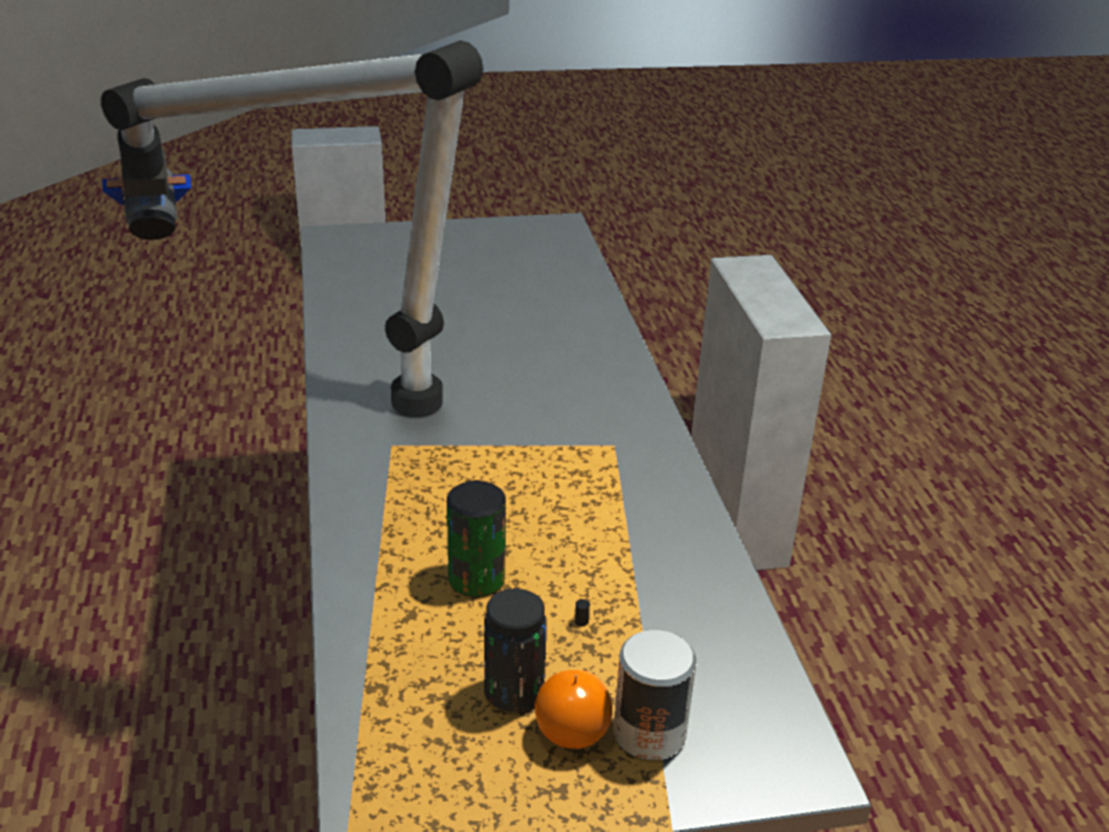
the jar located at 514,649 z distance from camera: 1185 millimetres
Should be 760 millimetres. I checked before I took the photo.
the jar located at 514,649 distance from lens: 760 millimetres
